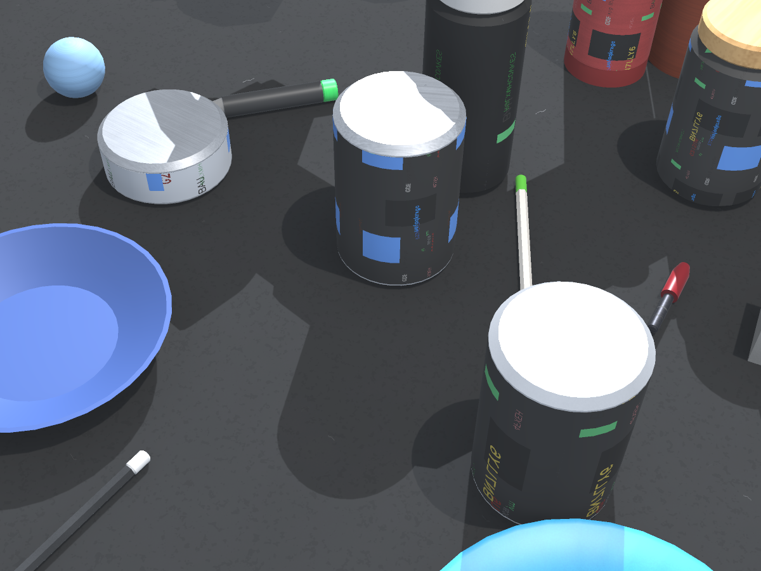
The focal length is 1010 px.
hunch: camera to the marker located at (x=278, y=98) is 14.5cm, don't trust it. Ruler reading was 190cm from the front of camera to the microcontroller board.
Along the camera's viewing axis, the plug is 60cm out.
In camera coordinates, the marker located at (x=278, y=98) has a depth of 71.7cm.
